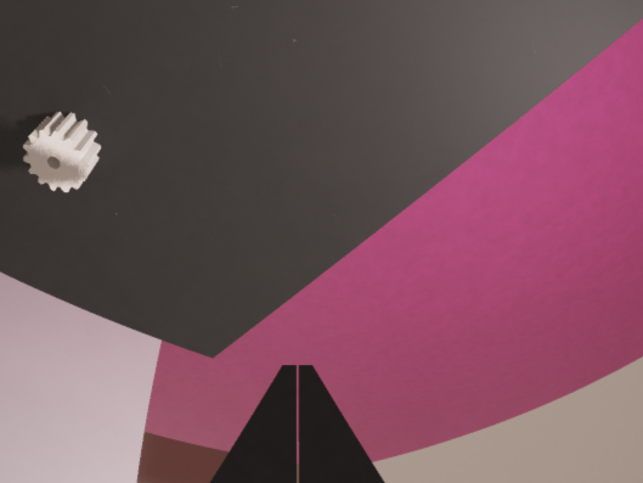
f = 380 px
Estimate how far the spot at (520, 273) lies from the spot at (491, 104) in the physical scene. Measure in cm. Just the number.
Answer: 184.8
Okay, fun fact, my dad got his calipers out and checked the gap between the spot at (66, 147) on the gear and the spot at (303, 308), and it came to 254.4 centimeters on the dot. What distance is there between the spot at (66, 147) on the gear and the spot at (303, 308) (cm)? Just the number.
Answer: 254.4
